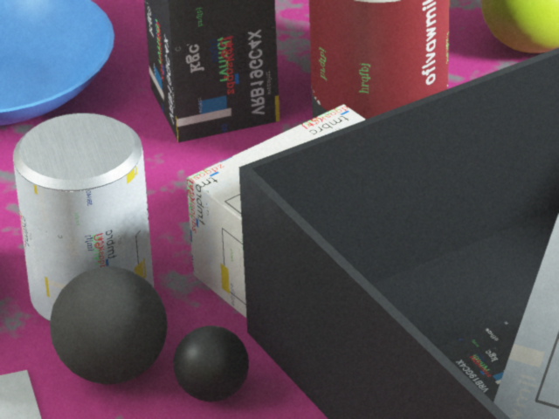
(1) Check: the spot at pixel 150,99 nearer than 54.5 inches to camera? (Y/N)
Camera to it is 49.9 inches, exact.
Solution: Y.
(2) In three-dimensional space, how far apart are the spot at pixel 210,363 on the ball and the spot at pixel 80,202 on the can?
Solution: 3.8 inches.
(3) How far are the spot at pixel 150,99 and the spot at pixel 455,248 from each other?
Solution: 8.6 inches.
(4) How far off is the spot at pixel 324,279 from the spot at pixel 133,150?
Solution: 5 inches.
